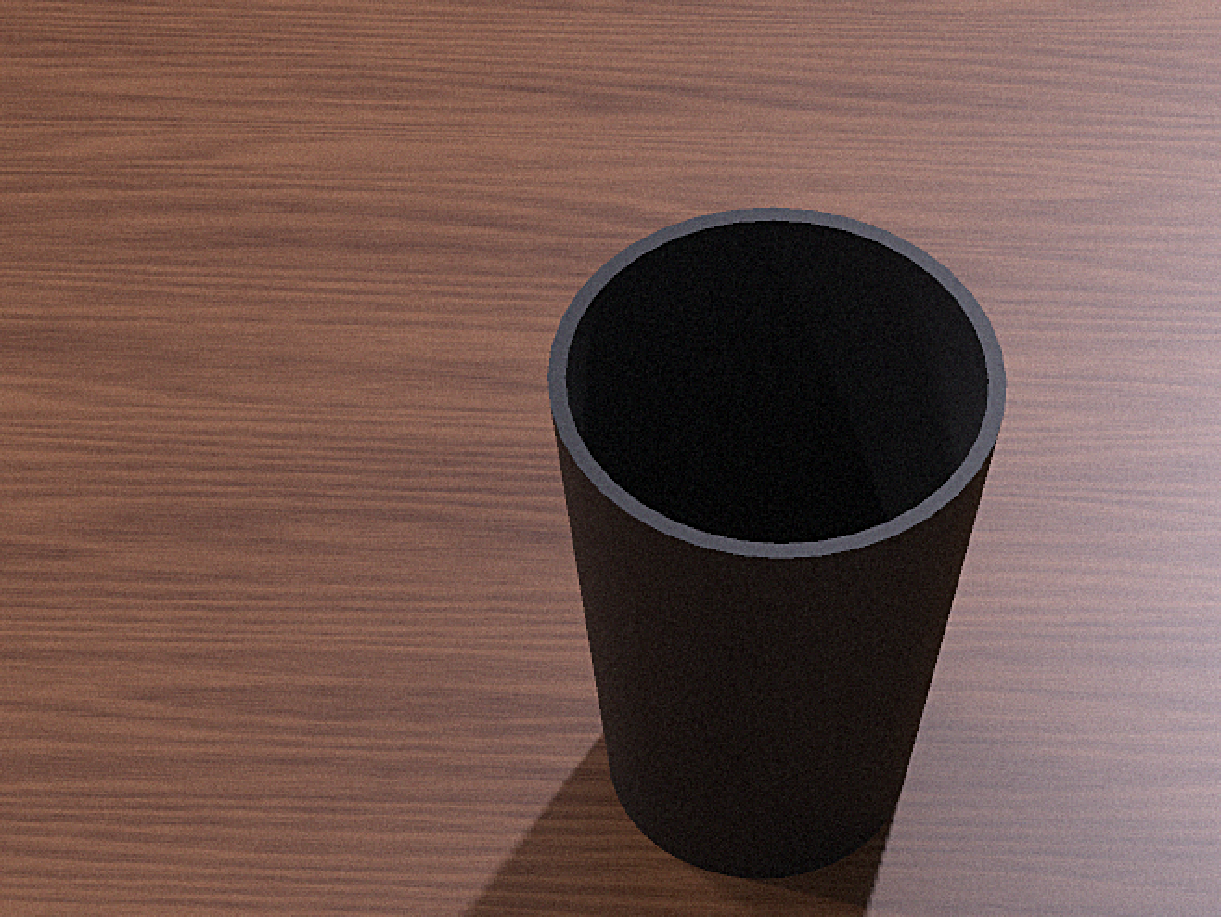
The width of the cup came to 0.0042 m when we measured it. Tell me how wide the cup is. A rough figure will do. I think there's been a mix-up: it looks like 0.07 m, not 0.0042 m.
